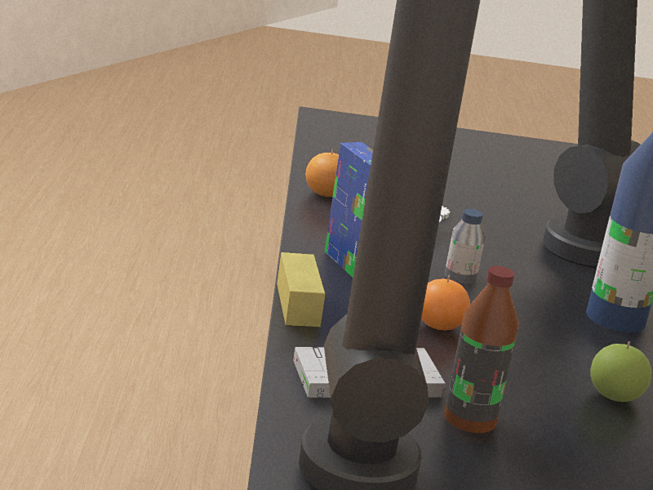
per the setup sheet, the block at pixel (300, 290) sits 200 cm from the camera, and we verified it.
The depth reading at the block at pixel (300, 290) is 200 cm.
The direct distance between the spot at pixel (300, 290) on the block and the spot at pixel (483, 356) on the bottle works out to 39.7 cm.
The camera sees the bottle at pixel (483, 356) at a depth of 172.8 cm.
